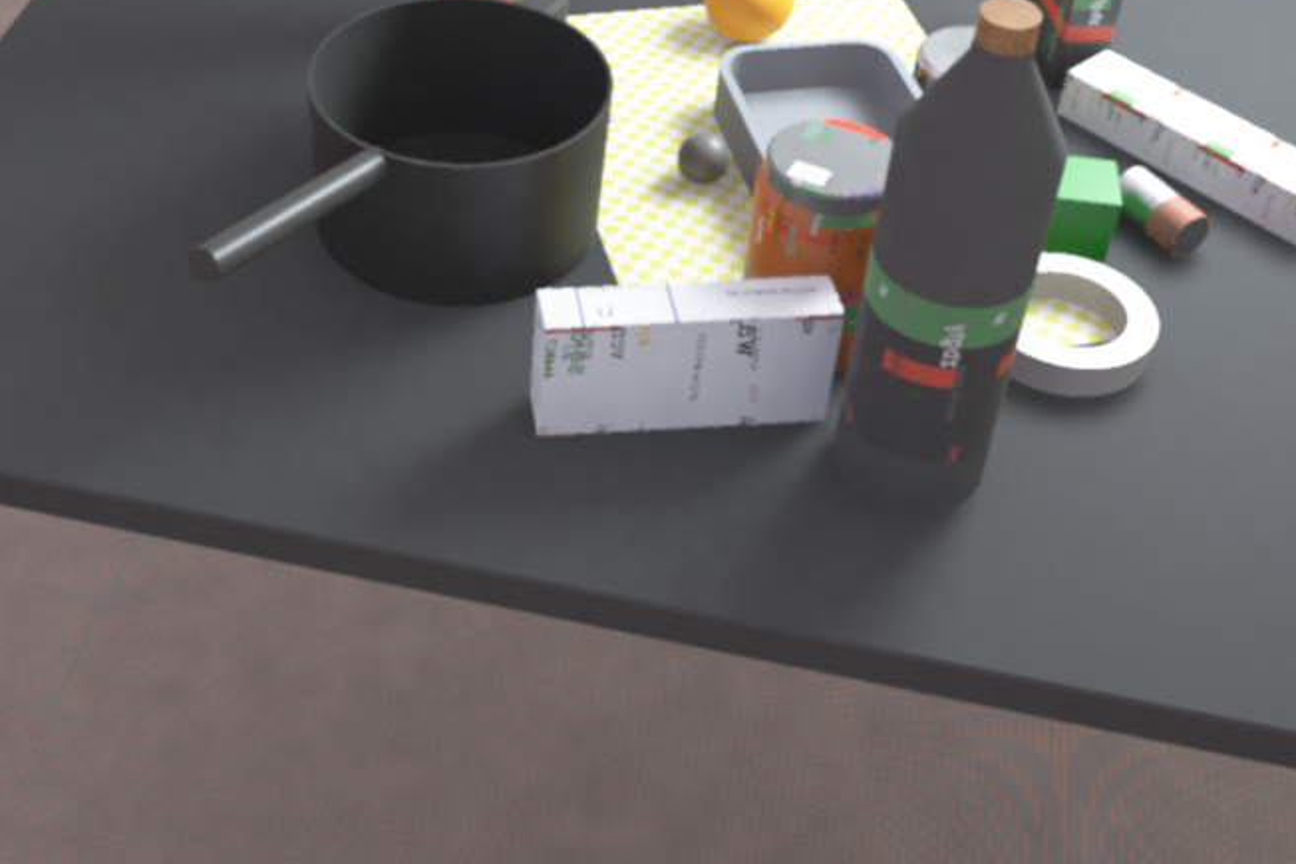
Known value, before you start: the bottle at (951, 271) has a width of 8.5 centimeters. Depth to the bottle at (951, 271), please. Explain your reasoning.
Physical size = 8.5 cm, as given
Endpoints: (876, 231), (1035, 274)
Size in pixels = √((1035 - 876)² + (274 - 231)²) = 165 px
Focal length ≈ 1950 px
Depth = focal length × physical size / size in pixels = 1950 × 8.5 / 165 = 100.5 cm
